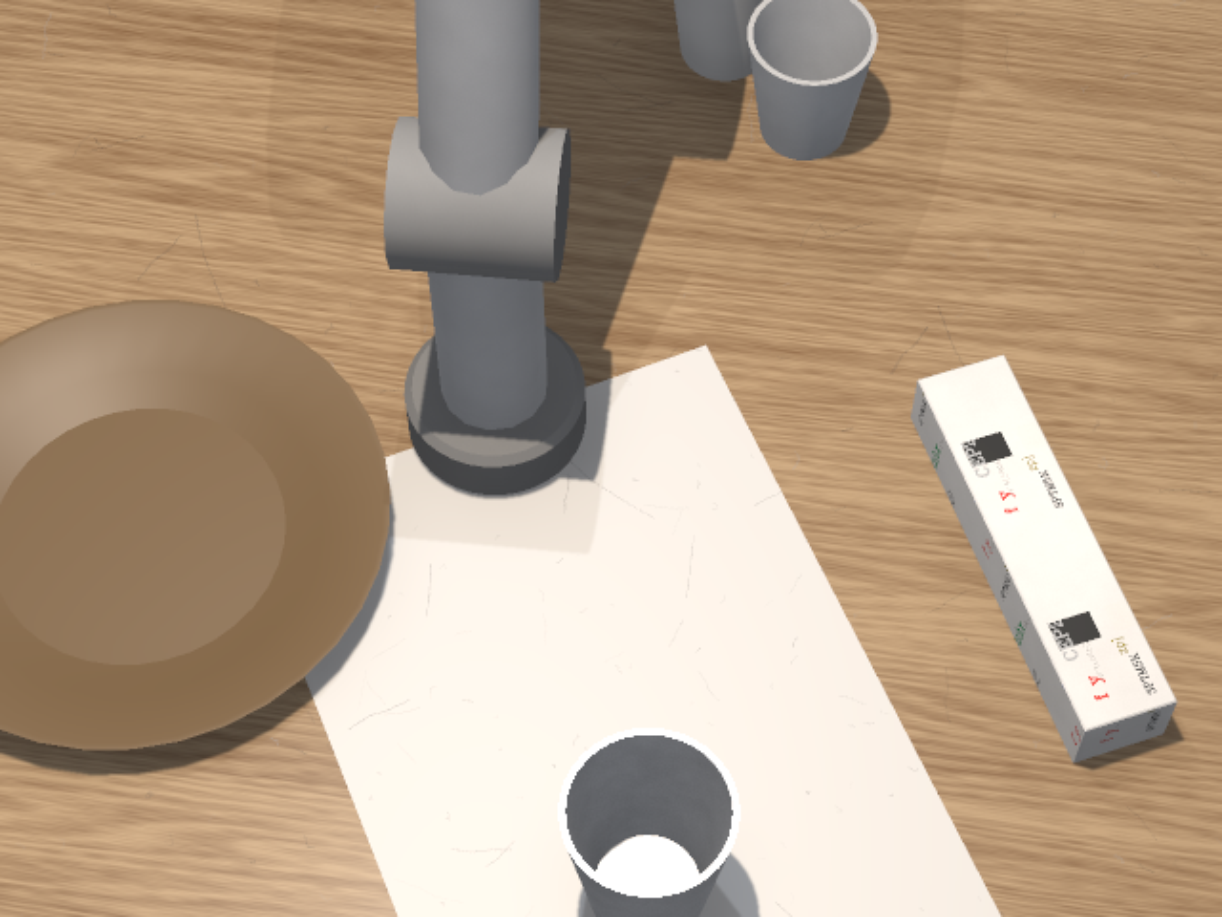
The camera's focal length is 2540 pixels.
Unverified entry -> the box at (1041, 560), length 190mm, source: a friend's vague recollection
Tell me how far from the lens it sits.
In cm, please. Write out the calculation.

Physical span: about 20.3 cm
Edge pixels: (945, 373), (1131, 744)
Apparent span = sqrt((1131 - 945)^2 + (744 - 373)^2) = 415 px
Distance from the camera = focal length * physical span / apparent span = 2540 * 20.3 / 415 = 124.2 cm
